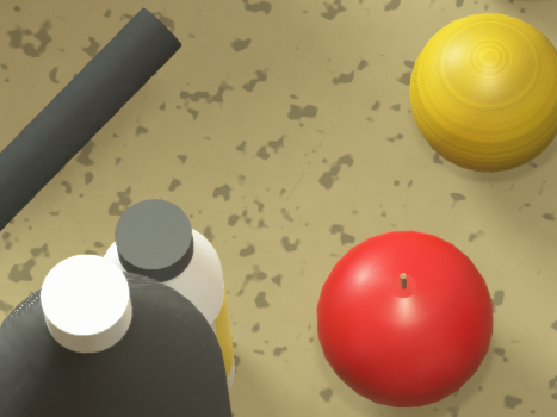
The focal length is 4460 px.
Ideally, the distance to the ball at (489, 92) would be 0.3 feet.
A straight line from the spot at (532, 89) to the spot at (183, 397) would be 1 foot long.
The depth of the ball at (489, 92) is 6 feet.
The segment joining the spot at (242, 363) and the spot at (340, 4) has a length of 0.6 feet.
